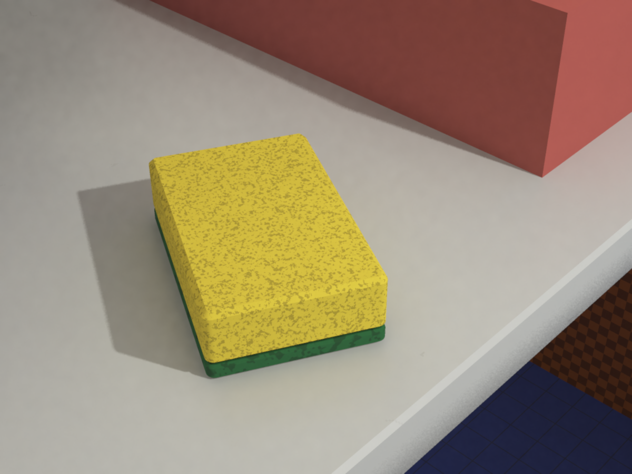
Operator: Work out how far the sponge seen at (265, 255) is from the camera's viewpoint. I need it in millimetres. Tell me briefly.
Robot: The depth of the sponge seen at (265, 255) is 350 millimetres.
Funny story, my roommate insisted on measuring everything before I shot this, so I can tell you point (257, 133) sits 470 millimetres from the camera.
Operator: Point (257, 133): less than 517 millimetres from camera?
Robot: Yes.
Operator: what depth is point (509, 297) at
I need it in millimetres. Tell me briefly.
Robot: Seen from the camera, point (509, 297) lies at a depth of 379 millimetres.
